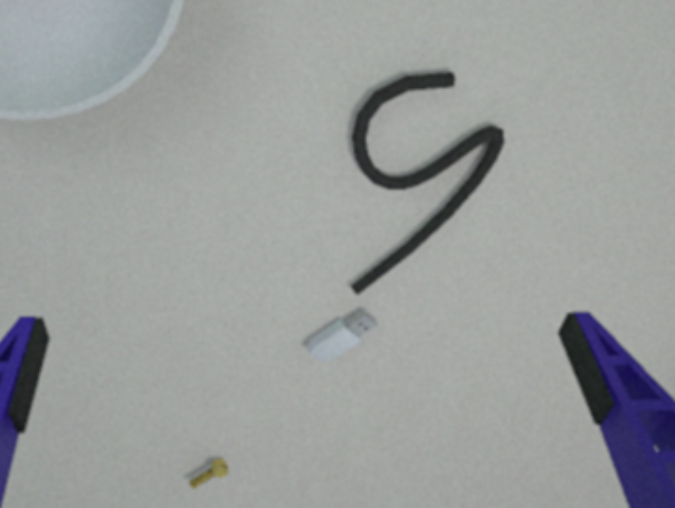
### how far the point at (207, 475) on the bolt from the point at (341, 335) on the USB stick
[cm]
It comes to 13.7 centimeters.

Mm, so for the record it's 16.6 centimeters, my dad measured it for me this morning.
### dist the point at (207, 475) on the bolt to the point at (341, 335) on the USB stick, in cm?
According to the information above, 16.6 centimeters.

